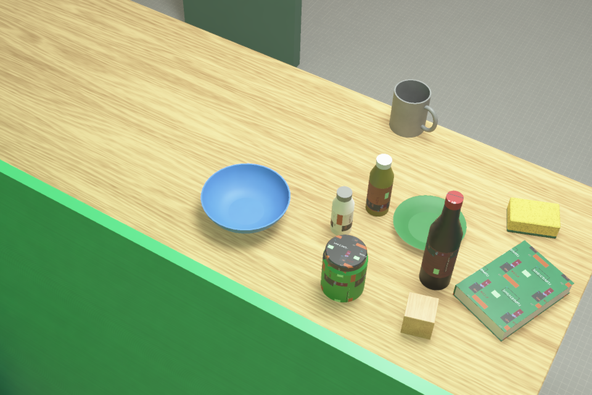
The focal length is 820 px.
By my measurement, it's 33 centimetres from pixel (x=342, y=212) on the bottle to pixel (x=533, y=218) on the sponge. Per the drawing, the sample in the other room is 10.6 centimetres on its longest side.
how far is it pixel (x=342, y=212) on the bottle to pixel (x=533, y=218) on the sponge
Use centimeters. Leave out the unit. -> 33
